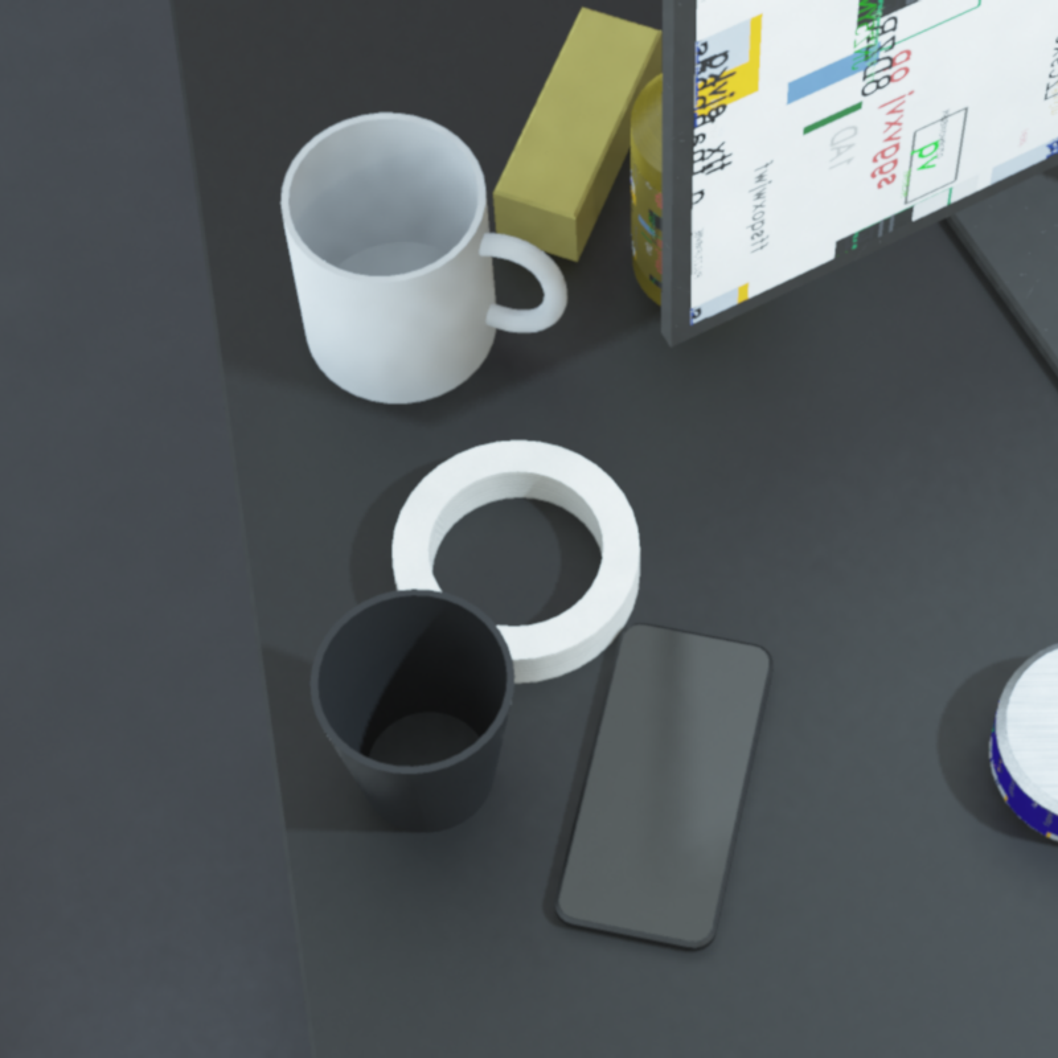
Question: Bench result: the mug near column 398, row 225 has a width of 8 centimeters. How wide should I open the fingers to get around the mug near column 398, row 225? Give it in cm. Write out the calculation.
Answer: Actual size ≈ 8.0 cm (as stated)
No estimate is needed, so the answer is 8.0 cm.
